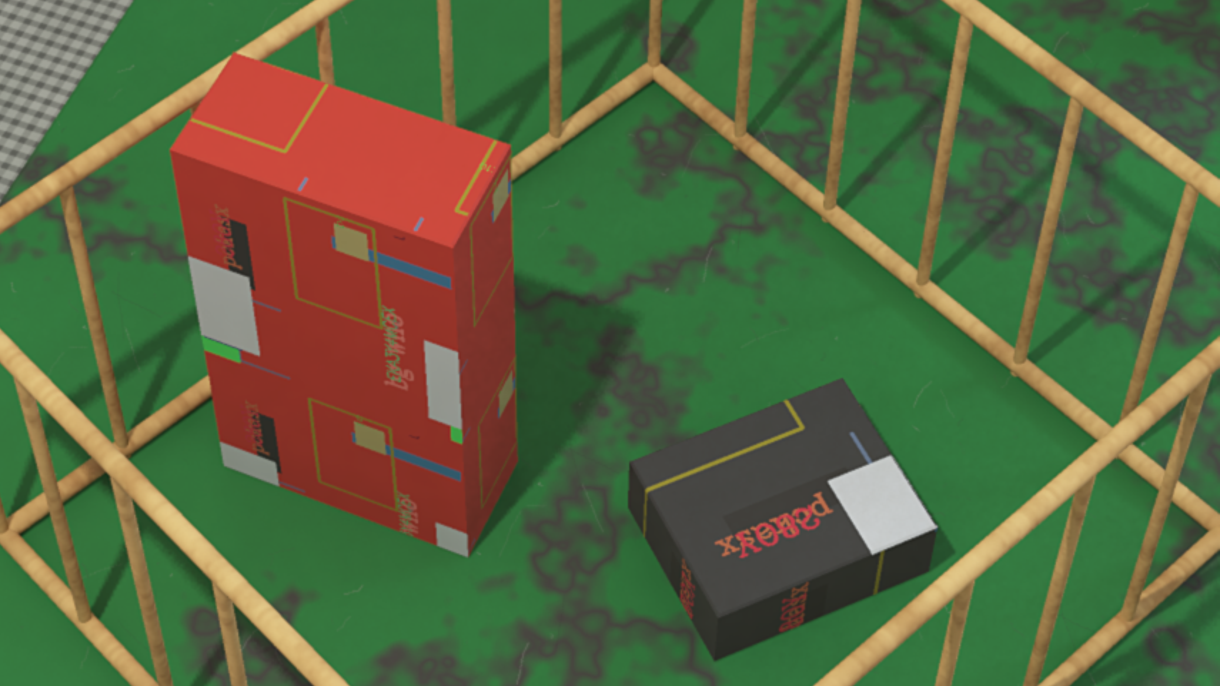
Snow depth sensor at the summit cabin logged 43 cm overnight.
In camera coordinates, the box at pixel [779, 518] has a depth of 92.4 cm.
